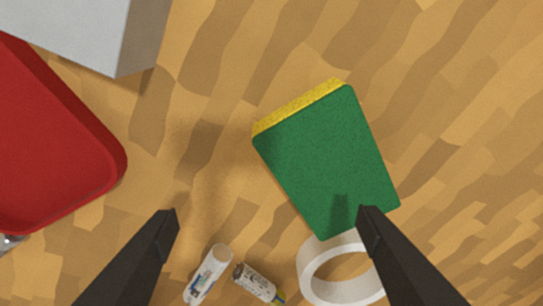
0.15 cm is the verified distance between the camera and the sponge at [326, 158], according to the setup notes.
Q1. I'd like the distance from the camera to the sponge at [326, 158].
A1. About 0.15 m, going by the photo. Is 0.15 cm a typo?

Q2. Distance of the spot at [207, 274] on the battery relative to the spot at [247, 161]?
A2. It comes to 0.11 m.

